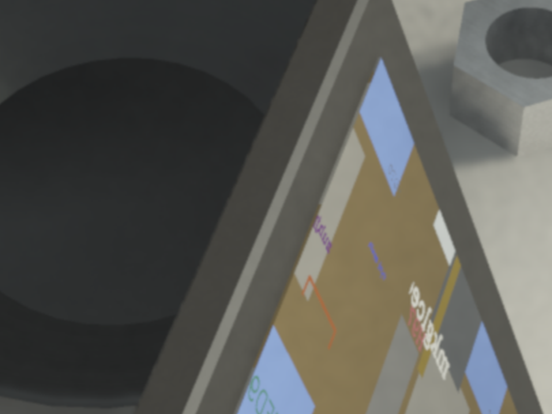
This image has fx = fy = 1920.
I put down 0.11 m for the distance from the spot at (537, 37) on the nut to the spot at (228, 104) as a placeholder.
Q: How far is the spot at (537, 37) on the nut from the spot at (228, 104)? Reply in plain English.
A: Straight-line distance, the spot at (537, 37) on the nut to the spot at (228, 104): 0.085 m.
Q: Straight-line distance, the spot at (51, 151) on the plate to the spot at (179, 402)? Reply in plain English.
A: The direct distance between the spot at (51, 151) on the plate and the spot at (179, 402) works out to 0.283 m.
